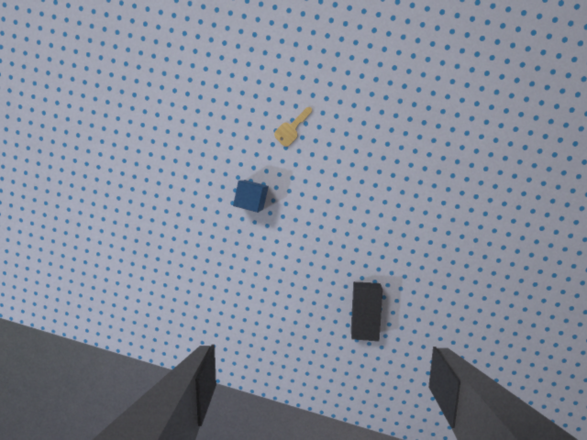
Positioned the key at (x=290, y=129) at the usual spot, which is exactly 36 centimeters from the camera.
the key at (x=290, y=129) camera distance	36 centimeters
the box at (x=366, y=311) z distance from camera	36 centimeters
